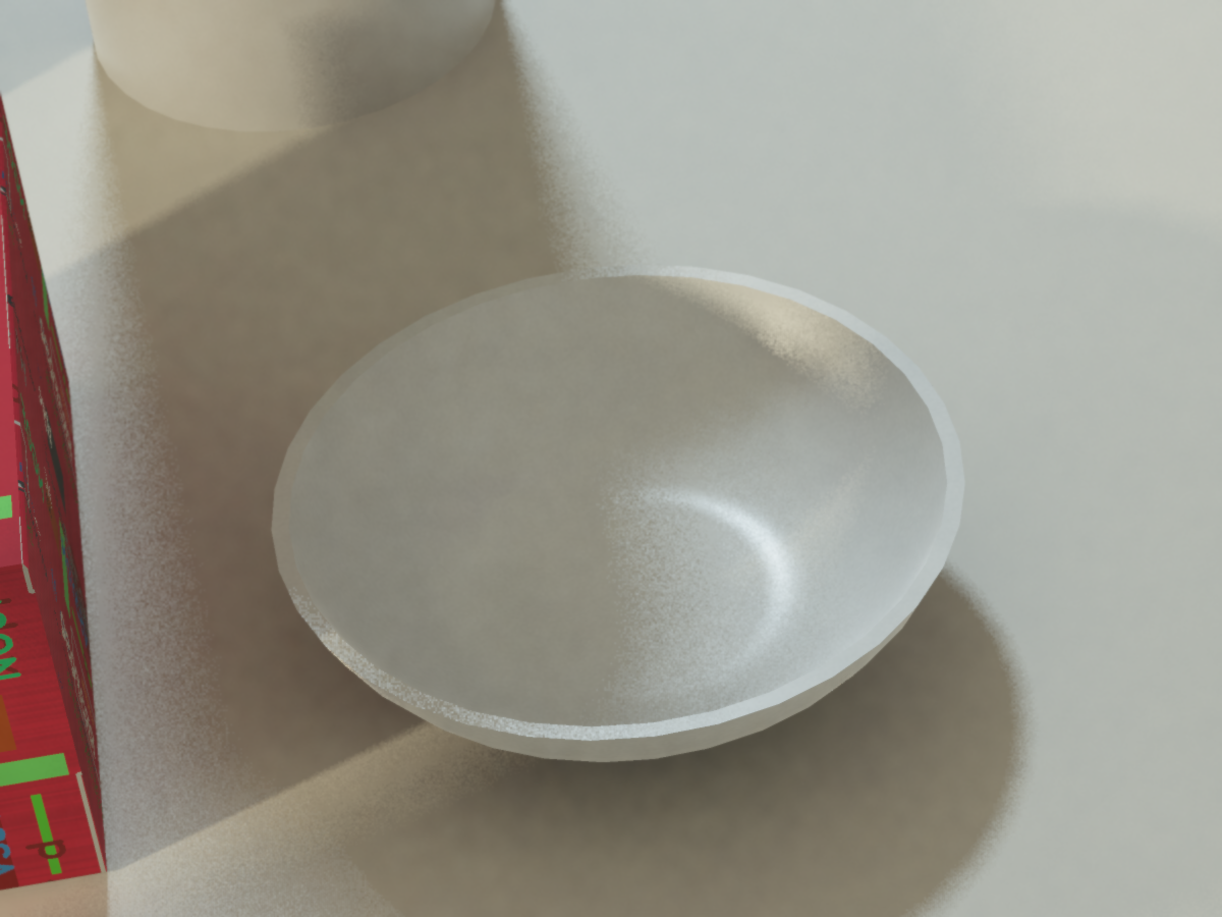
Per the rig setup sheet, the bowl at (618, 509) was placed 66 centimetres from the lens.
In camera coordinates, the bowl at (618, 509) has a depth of 66 centimetres.
